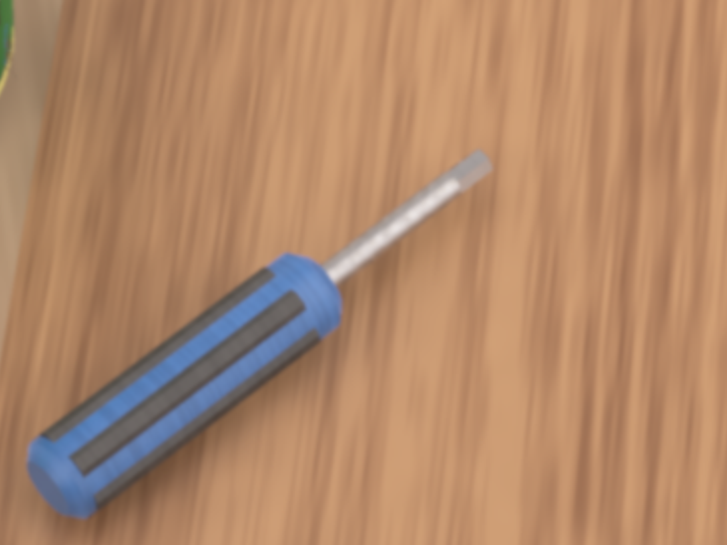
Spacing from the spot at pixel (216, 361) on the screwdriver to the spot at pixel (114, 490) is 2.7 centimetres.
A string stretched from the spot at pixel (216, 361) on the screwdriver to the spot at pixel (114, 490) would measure 2.7 centimetres.
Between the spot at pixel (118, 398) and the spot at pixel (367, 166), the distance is 7 centimetres.
